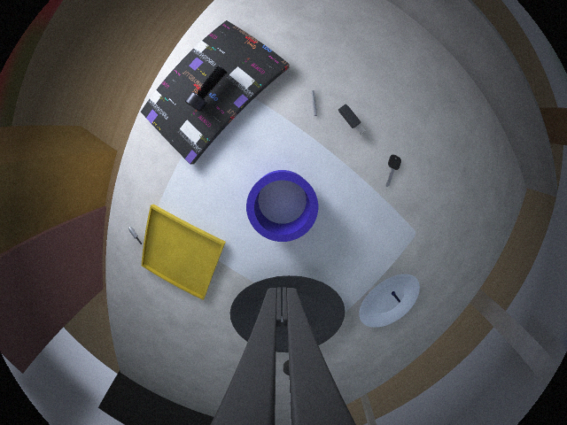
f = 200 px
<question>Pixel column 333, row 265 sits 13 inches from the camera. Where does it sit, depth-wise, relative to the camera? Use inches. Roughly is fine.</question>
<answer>13 inches</answer>
